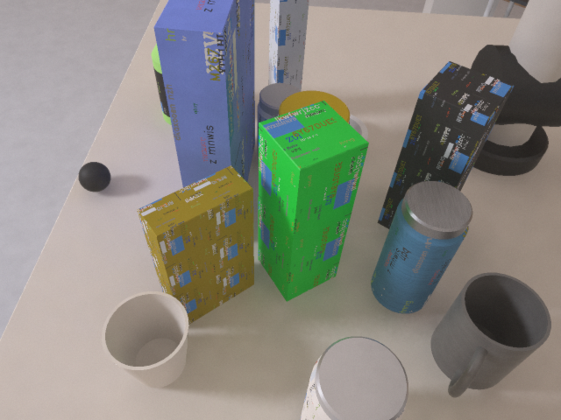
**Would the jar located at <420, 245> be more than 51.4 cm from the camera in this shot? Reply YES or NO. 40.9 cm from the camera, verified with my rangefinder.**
NO

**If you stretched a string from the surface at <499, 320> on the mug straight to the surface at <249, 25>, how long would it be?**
41.2 cm

